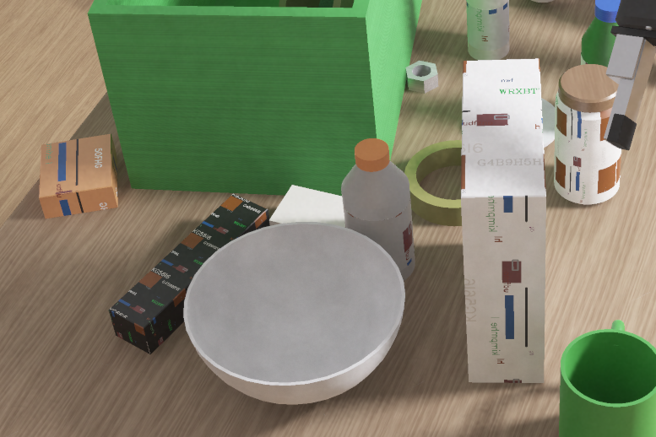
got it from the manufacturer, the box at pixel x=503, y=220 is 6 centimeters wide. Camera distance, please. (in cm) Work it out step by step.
Actual span ≈ 6.0 cm (given)
Edges: (462, 221), (545, 221)
Span in pixels = 545 − 462 = 83 px
Focal length ≈ 1390 px
Distance from the camera = focal length × actual span ÷ span in pixels = 1390 × 6.0 ÷ 83 = 100.5 cm
